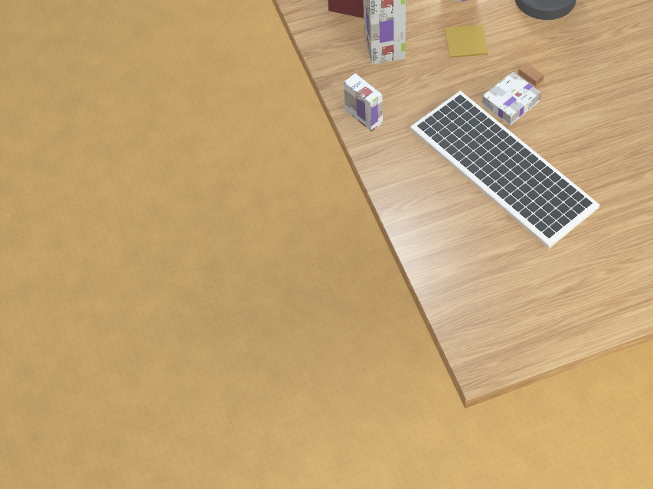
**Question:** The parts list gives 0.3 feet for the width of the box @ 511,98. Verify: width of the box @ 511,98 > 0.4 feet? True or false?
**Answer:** False.

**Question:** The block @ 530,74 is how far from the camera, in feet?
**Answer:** 8.8 feet.

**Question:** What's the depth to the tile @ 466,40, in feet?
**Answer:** 9 feet.

